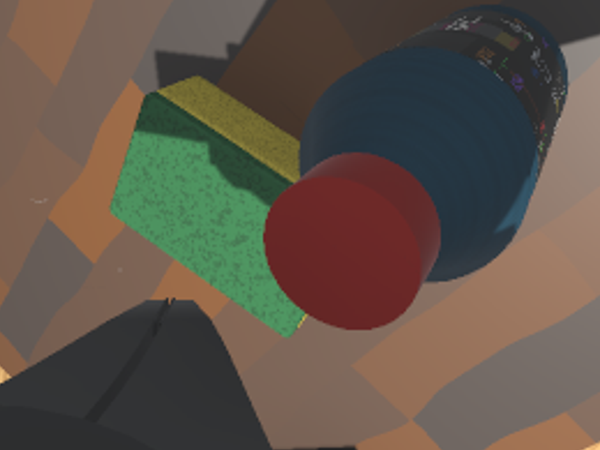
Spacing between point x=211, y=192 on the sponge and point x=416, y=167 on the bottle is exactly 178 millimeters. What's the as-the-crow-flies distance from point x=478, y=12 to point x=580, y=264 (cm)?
12.7 cm

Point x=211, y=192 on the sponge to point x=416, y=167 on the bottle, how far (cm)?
17.8 cm

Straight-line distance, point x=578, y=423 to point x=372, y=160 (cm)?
25.2 cm

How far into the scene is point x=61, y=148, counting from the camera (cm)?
41.3 cm

